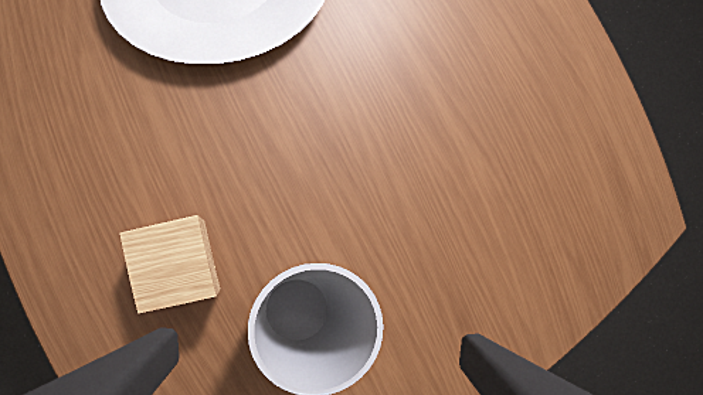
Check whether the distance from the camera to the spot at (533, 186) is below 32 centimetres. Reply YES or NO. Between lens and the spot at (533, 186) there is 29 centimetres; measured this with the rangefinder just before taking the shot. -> YES.
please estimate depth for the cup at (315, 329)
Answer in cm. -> 24 centimetres.
